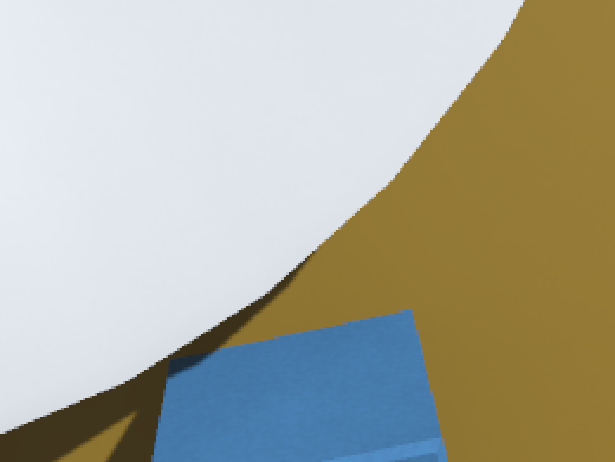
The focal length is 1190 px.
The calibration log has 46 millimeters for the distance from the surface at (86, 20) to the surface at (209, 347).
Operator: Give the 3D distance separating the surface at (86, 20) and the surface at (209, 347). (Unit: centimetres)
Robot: The segment joining the surface at (86, 20) and the surface at (209, 347) has a length of 4.6 centimeters.
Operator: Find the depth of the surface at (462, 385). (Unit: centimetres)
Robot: The distance between the lens and the surface at (462, 385) is 15.4 centimeters.
